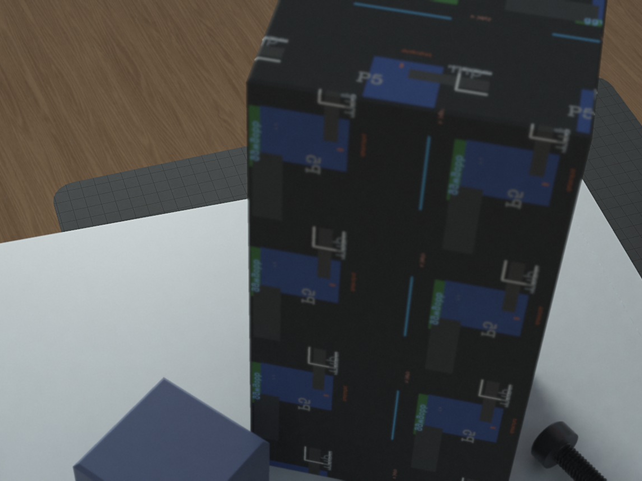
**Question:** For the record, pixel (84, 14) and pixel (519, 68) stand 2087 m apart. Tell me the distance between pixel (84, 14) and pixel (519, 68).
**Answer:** It looks closer to 2087 millimeters, so I'd double-check that 2087 m.

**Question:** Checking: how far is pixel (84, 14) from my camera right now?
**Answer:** 2331 millimeters

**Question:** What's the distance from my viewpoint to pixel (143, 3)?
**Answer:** 2359 millimeters

